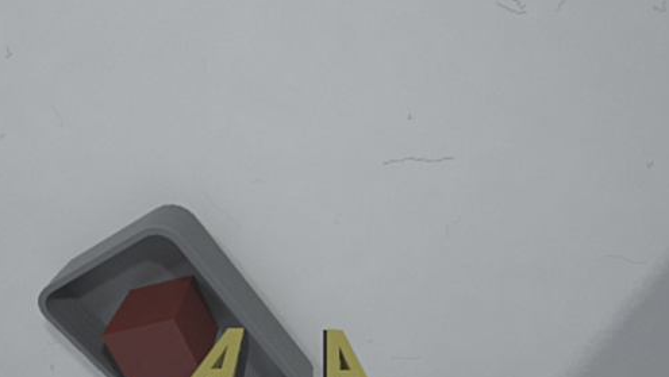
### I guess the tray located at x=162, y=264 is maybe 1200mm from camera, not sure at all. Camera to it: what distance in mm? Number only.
208

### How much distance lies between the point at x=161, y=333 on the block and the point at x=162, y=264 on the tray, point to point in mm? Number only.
35

